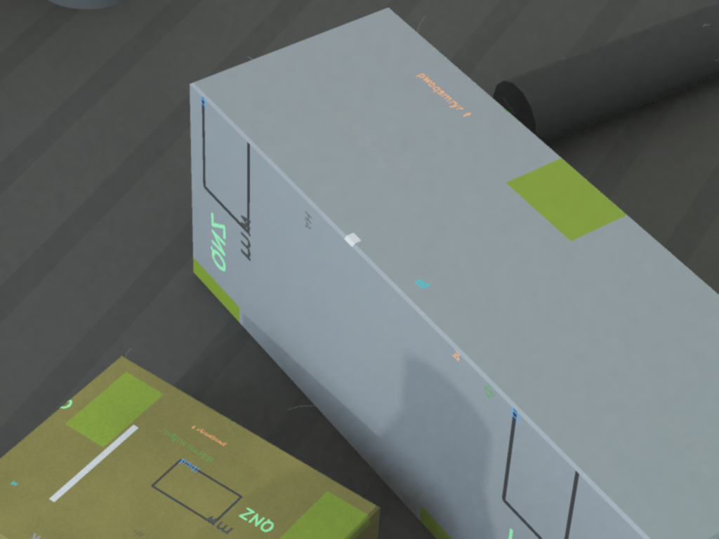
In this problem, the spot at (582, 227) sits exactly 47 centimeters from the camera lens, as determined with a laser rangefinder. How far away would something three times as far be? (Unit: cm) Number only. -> 141
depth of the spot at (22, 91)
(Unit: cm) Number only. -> 59.8
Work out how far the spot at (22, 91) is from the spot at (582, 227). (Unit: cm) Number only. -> 19.8
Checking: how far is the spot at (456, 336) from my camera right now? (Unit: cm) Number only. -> 44.3
